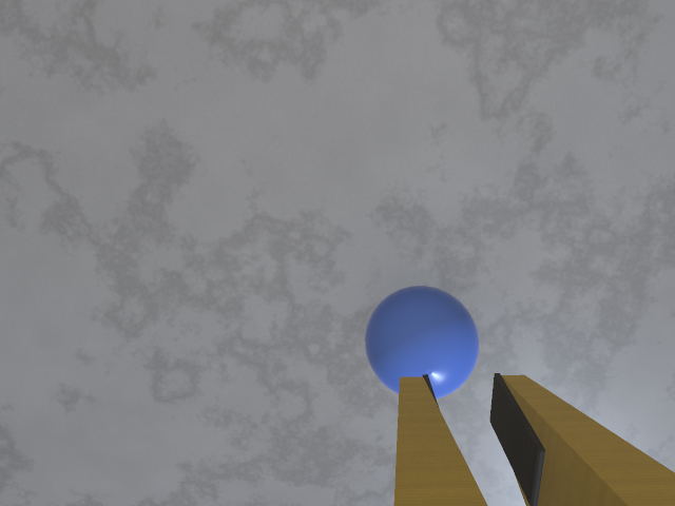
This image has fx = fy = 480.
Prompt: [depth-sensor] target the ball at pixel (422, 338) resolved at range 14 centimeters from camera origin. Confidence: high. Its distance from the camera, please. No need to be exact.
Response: 14 centimeters

